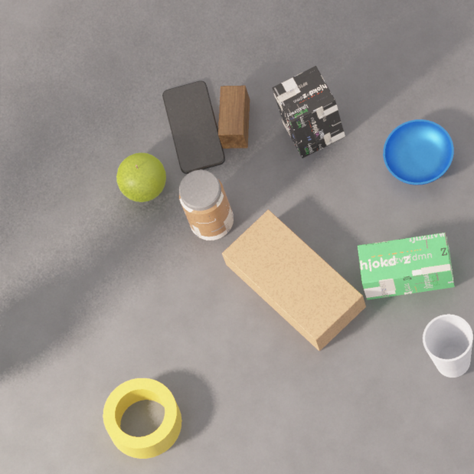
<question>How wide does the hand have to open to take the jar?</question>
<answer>Probably around 0.07 metres.</answer>
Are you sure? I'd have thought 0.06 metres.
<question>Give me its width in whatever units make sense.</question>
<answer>Around 0.07 metres, I'd say.</answer>
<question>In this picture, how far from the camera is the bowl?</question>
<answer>Maybe 4.86 metres.</answer>
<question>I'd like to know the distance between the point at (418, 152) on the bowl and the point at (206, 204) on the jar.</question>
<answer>Around 0.36 metres.</answer>
